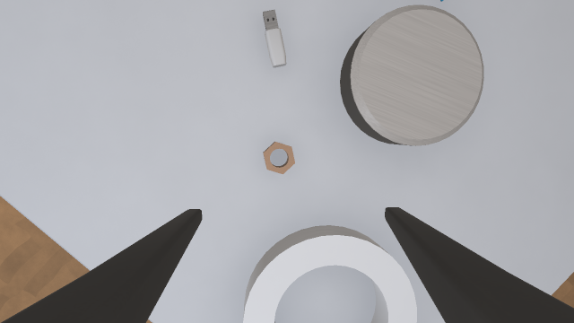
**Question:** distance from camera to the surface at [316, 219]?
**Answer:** 24.8 centimeters

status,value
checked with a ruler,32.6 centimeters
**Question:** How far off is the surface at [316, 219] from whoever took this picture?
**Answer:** 32.6 centimeters

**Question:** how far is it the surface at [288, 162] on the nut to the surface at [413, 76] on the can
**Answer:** 12.3 centimeters

